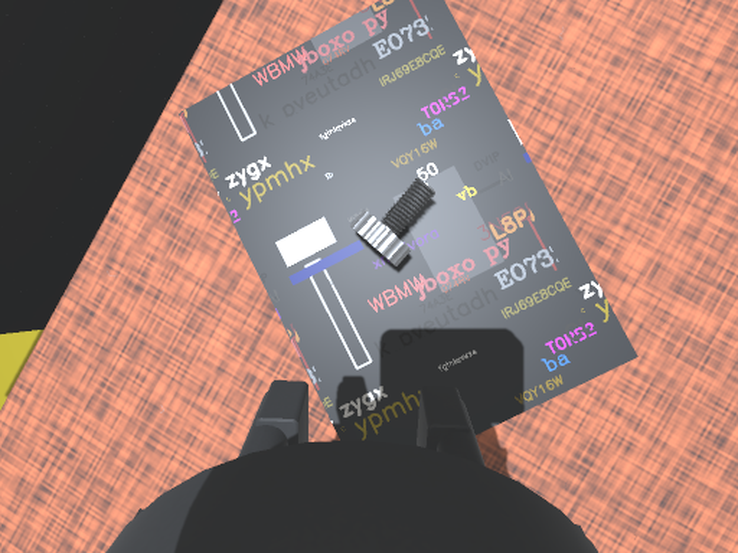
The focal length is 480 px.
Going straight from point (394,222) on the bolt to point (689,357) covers 7 inches.
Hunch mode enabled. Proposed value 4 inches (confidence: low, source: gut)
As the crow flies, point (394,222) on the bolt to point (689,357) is 7 inches.
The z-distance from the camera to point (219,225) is 11 inches.
